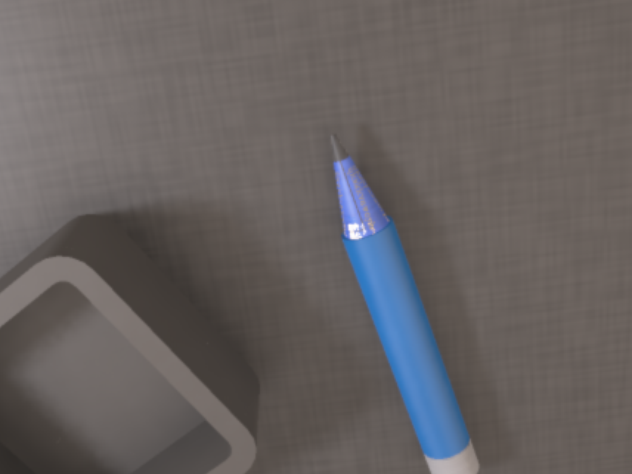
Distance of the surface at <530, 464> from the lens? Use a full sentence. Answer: The surface at <530, 464> sits 0.322 m from the camera.
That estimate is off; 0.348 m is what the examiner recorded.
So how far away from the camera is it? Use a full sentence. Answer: The surface at <530, 464> sits 0.348 m from the camera.
